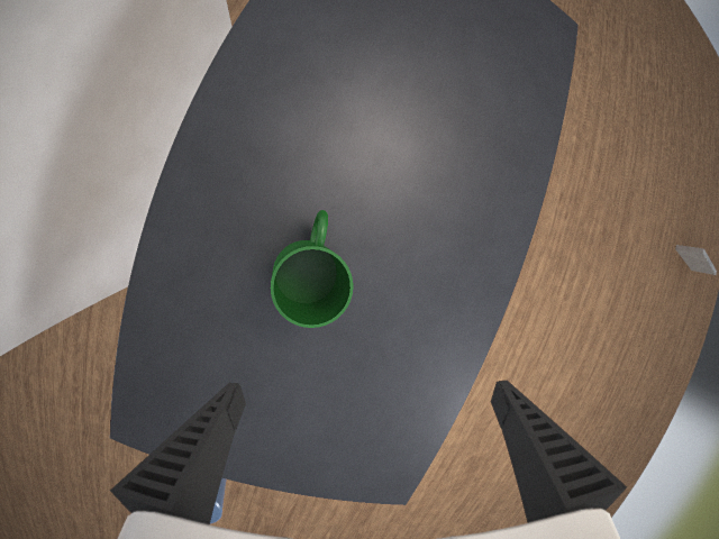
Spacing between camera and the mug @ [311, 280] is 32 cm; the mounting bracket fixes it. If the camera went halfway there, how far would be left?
16 cm
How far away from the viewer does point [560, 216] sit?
120 cm
